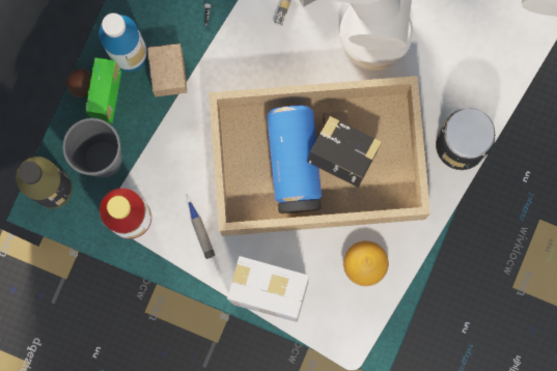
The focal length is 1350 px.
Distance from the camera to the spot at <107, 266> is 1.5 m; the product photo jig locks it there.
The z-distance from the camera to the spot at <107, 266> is 1.5 m.
